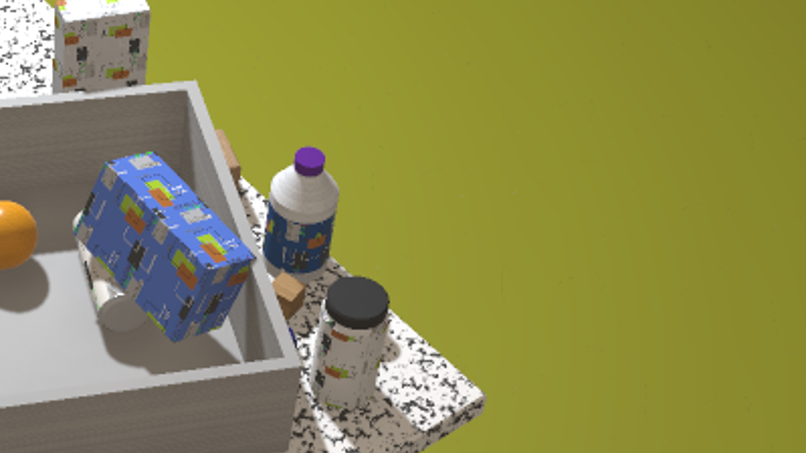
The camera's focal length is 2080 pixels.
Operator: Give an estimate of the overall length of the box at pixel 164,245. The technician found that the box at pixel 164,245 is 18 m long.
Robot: About 18 cm, going by the photo. Is 18 m a typo?
